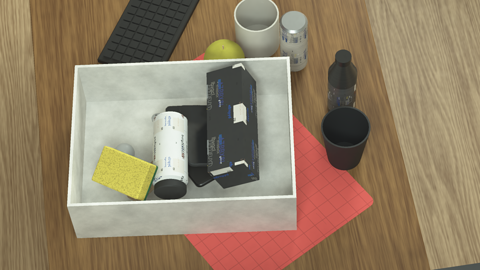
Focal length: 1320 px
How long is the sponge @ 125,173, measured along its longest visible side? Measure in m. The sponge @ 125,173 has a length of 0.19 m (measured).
0.19

